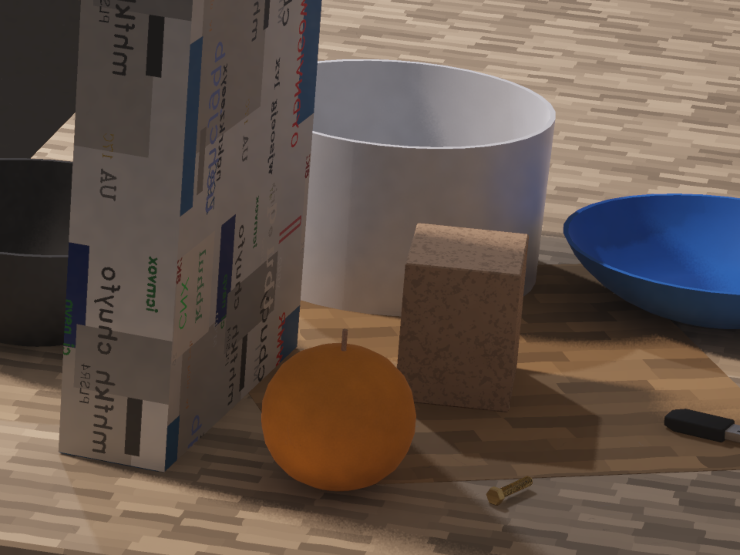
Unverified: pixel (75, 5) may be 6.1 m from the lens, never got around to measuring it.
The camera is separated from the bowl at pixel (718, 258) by 2.09 m.
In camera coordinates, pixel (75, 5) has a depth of 5.38 m.
